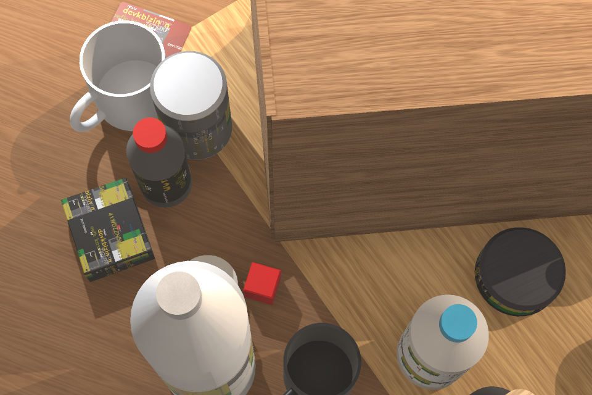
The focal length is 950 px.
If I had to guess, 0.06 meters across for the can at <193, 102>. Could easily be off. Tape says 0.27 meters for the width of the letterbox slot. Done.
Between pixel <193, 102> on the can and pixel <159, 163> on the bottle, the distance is 0.07 meters.
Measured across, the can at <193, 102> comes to 0.07 meters.
